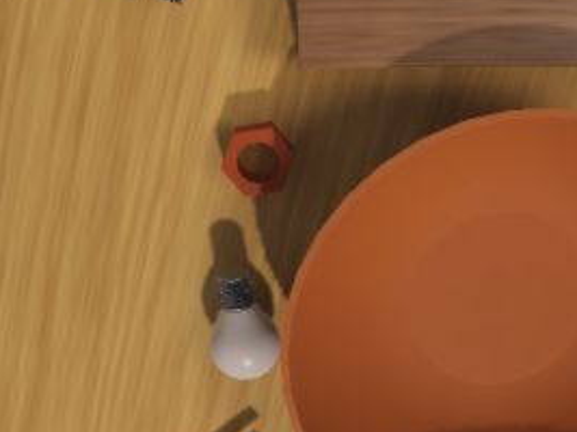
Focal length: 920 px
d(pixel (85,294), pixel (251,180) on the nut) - 9 cm
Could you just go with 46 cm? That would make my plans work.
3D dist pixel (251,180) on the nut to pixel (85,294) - 9 cm
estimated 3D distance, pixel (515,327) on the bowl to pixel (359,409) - 8 cm
